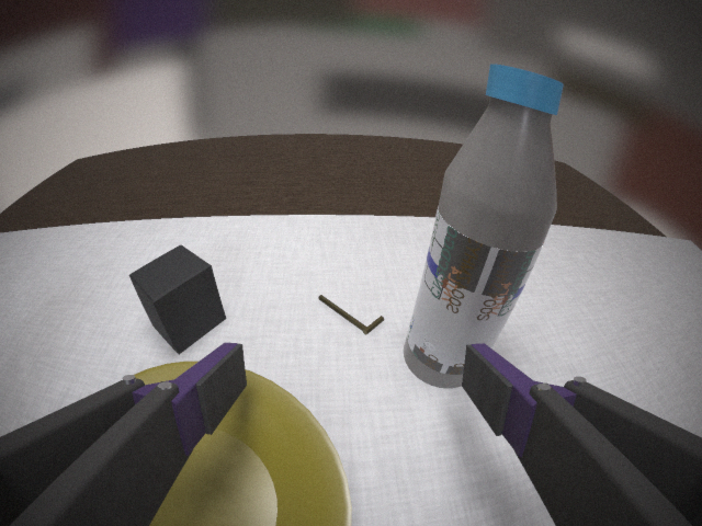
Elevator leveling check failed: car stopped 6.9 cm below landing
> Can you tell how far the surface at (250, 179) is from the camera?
Around 266.4 cm.
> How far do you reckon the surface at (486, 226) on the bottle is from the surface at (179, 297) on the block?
Approximately 16.1 cm.
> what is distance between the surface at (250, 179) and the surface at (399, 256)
It's about 269 cm.
